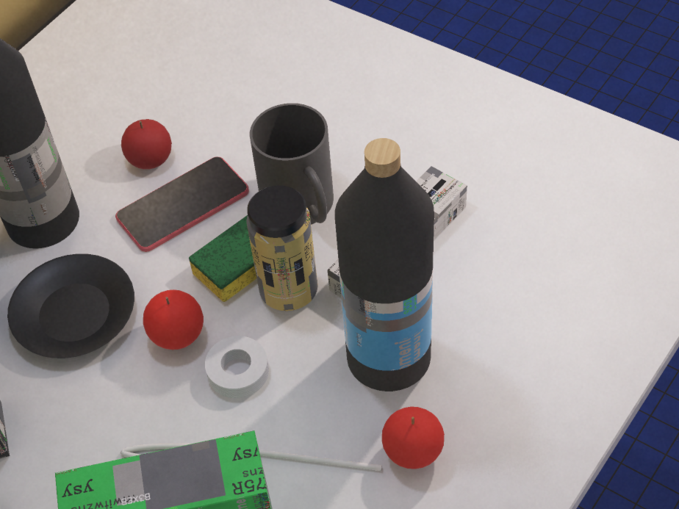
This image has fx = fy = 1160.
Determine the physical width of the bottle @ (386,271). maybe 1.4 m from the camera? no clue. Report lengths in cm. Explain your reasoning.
Distance from the camera ~ 105.3 cm
Edges: (339, 264), (432, 264)
Span in the image = 432 - 339 = 93 px
True span = distance from the camera * span in the image / focal length = 105.3 * 93 / 1160 = 8.4 cm
